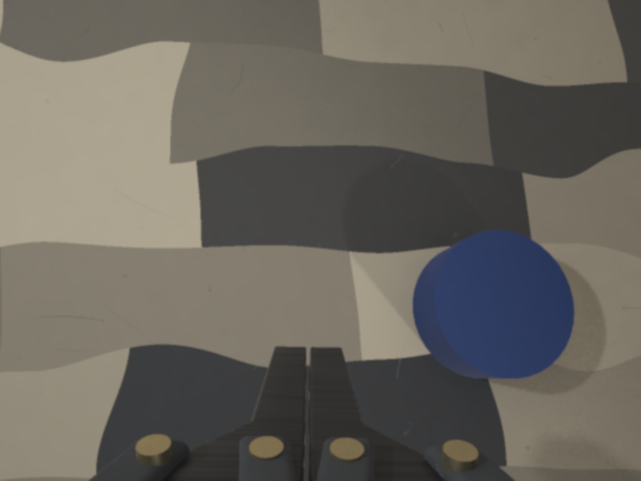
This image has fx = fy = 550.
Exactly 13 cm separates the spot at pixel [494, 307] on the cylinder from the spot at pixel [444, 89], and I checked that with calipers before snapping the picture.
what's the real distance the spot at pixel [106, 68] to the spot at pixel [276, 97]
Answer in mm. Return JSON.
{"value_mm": 89}

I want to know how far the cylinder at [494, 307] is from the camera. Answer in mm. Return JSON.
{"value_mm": 256}

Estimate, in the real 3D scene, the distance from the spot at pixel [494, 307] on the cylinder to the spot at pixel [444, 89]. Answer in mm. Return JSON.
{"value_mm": 130}

